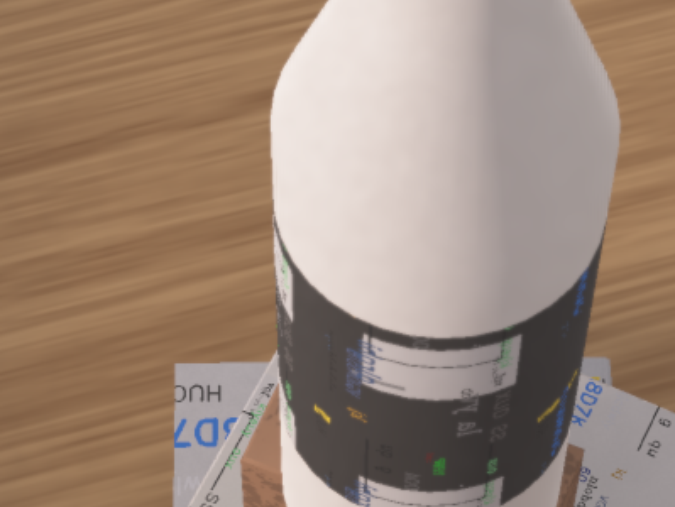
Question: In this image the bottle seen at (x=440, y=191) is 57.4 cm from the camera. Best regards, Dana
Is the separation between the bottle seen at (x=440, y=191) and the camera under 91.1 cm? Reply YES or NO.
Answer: YES

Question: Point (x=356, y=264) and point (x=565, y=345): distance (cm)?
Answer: 7.5

